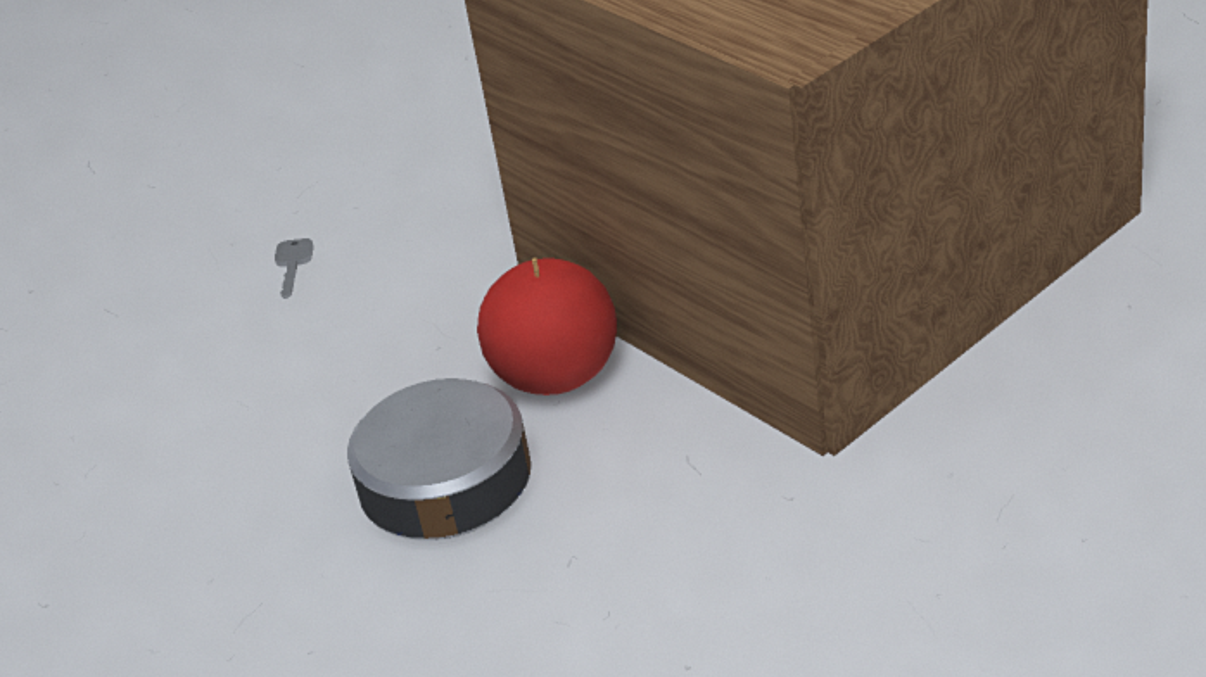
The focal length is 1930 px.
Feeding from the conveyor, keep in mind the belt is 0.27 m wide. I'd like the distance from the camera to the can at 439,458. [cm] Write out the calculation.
True size ≈ 8.2 cm
Edge pixels: (354, 480), (525, 437)
Apparent size = √((525 - 354)² + (480 - 437)²) = 176 px
Depth = focal length × true size / apparent size = 1930 × 8.2 / 176 = 89.9 cm
